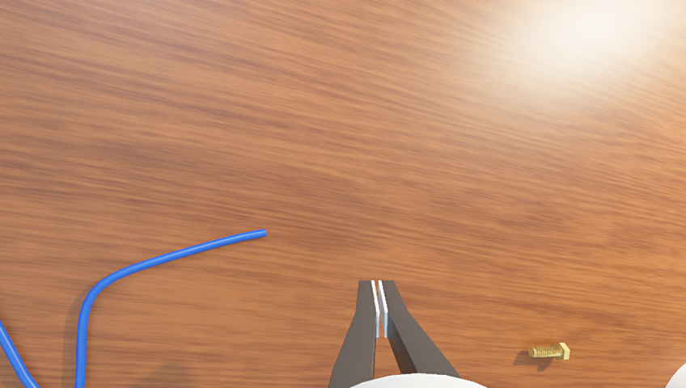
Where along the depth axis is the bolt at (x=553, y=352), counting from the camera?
24.7 cm
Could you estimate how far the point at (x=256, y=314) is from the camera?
20.3 cm
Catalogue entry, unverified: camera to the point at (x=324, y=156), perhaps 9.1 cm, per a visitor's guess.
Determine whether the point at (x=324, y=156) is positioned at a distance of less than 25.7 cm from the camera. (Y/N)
Y
